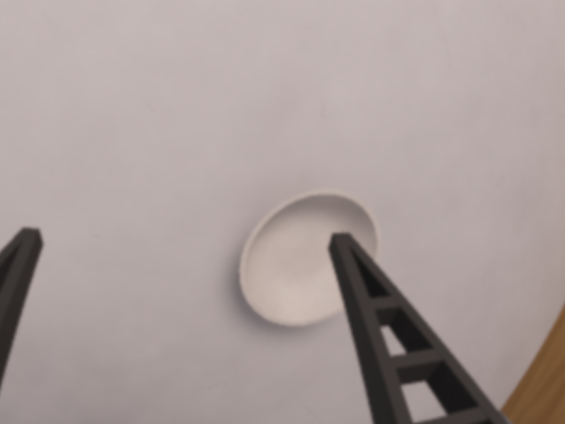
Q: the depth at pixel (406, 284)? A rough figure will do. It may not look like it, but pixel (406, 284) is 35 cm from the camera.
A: Pixel (406, 284) sits 35 cm from the camera.
